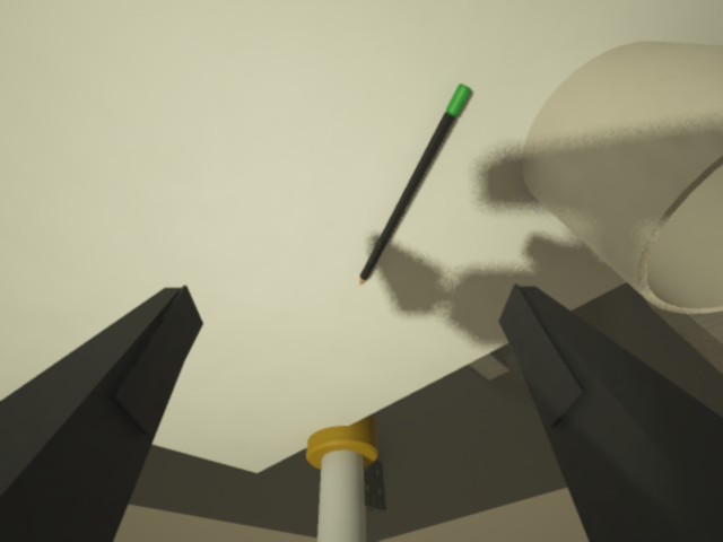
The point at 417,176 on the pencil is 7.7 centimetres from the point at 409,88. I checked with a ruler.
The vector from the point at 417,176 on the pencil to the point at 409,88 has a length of 7.7 centimetres.
